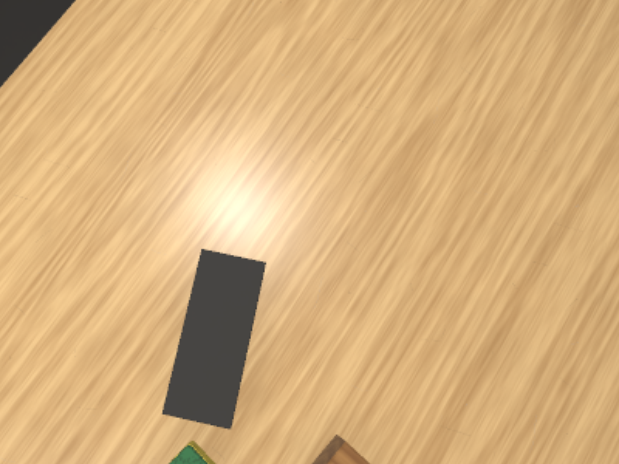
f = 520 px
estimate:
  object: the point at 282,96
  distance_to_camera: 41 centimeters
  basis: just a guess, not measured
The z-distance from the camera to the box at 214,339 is 37.5 centimeters.
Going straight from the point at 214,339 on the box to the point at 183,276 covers 7.2 centimeters.
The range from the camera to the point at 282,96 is 47.4 centimeters.
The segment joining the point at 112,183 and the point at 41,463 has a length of 23.2 centimeters.
